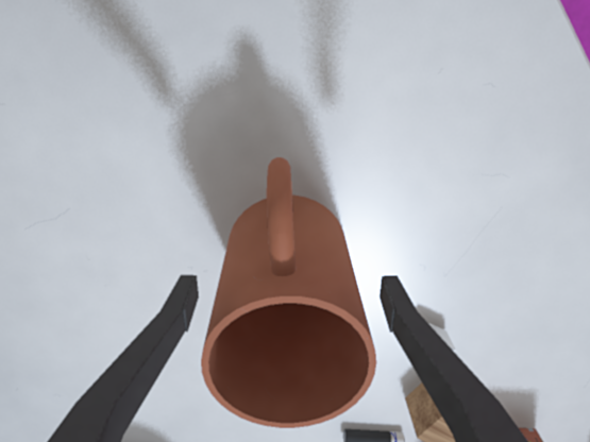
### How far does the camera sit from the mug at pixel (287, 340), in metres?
~0.234 metres

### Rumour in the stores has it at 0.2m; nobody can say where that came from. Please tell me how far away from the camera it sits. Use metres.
~0.234 metres

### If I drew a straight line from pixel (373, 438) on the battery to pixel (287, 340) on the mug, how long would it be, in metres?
~0.143 metres

